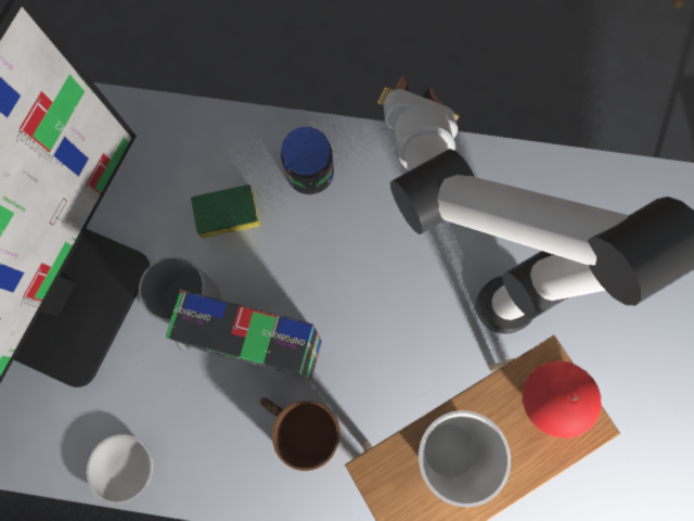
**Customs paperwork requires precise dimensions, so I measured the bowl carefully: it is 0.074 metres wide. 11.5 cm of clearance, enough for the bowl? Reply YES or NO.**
YES

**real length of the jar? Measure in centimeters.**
8.6

